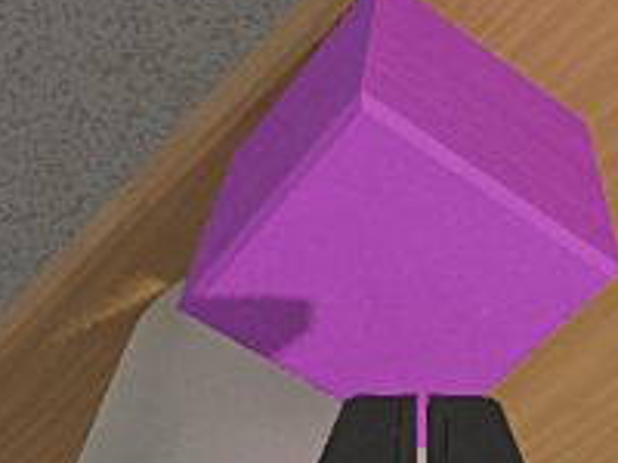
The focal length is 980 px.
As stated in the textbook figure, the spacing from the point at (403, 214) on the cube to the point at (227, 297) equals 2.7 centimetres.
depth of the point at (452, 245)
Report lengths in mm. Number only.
124
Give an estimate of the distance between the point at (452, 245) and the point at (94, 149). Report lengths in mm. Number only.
930
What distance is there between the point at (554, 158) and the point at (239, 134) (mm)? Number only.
57
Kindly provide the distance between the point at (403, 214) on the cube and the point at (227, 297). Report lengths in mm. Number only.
27
